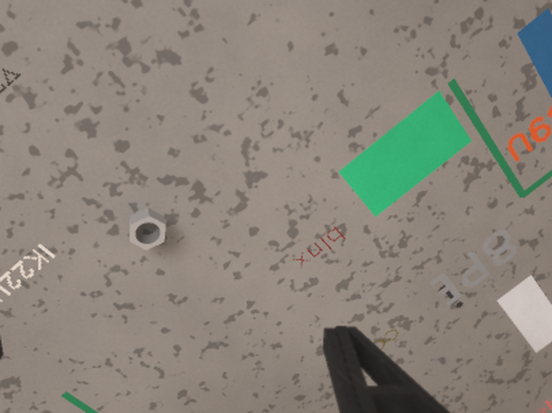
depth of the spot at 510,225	207 mm
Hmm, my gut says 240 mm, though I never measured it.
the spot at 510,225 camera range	207 mm
